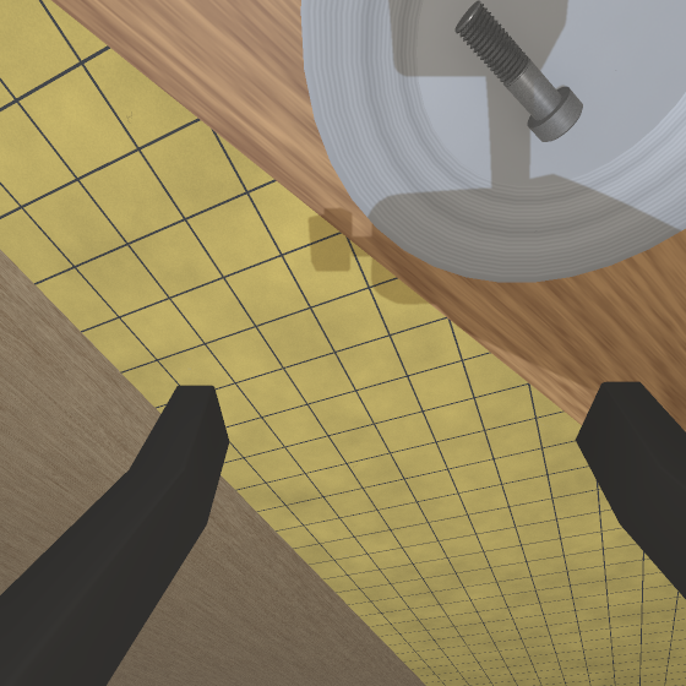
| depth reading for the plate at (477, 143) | 19cm |
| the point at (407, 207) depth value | 20cm |
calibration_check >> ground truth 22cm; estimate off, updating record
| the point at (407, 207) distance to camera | 22cm |
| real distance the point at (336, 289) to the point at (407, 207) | 7cm |
